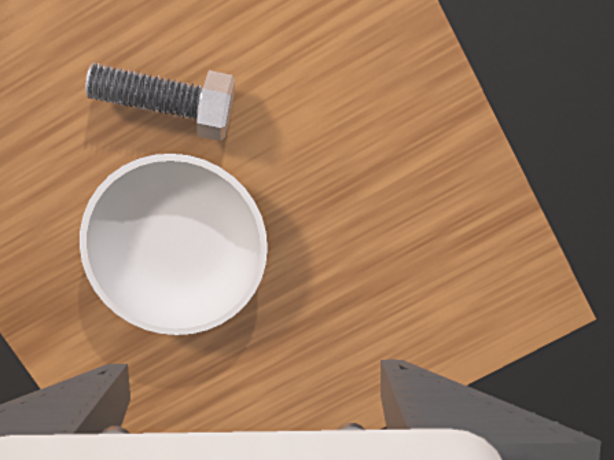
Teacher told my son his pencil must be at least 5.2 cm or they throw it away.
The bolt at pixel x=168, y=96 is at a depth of 30.5 cm.
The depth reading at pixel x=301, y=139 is 32.9 cm.
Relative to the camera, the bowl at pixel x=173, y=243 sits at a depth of 33.5 cm.
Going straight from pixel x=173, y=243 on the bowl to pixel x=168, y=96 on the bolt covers 7 cm.
